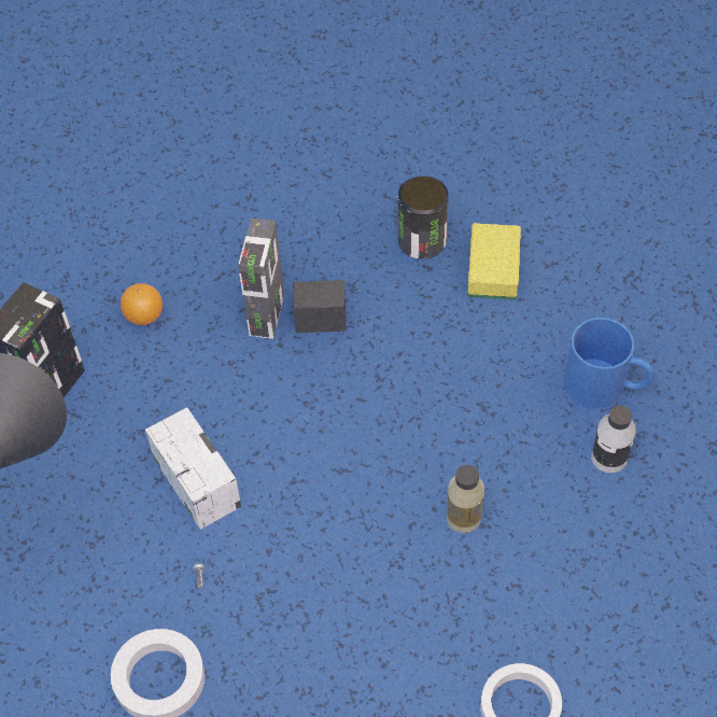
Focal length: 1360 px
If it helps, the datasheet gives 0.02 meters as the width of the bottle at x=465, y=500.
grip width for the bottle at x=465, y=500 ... 0.02 meters
